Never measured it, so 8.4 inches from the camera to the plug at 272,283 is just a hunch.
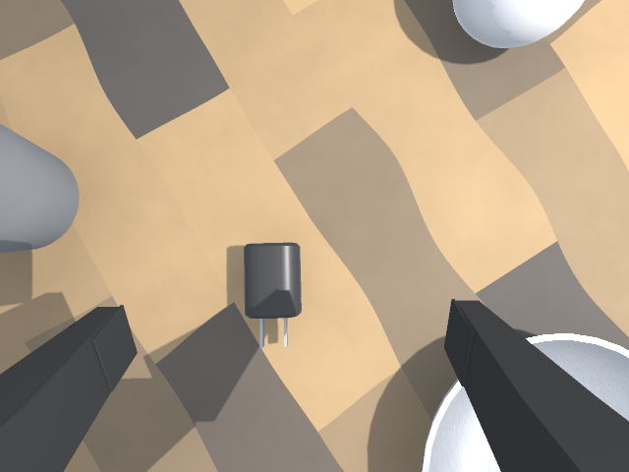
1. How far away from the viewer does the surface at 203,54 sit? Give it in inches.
8.4 inches
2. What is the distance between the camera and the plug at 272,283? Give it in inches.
7.2 inches
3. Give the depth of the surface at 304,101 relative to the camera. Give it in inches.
8.4 inches
